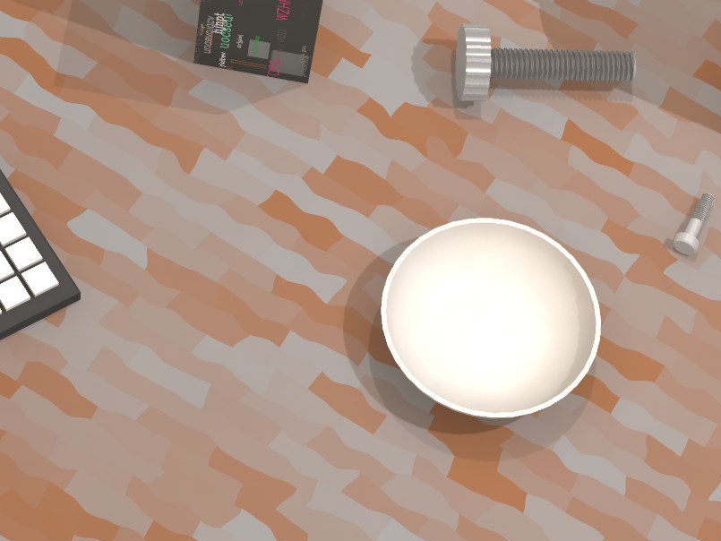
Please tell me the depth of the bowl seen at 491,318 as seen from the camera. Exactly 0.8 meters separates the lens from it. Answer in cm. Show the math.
Depth = 80.0 cm, as given
So the depth is 80.0 cm.
